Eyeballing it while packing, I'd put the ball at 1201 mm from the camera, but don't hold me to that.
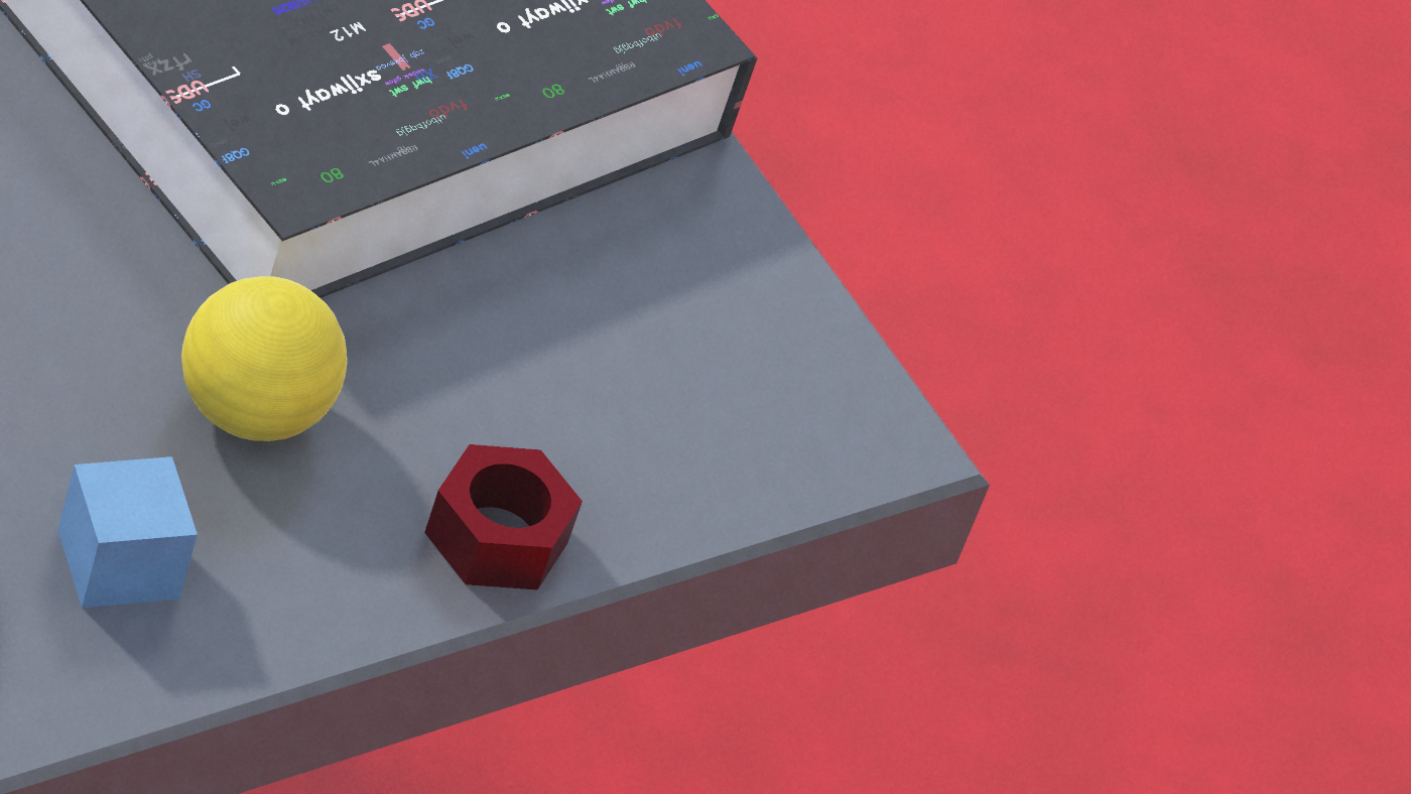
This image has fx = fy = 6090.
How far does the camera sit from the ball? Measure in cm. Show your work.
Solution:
Actual size ≈ 3.3 cm
Edge pixels: (190, 322), (337, 395)
Size in pixels = √((337 - 190)² + (395 - 322)²) = 164 px
Distance = focal length · actual size / size in pixels = 6090 · 3.3 / 164 = 122.5 cm
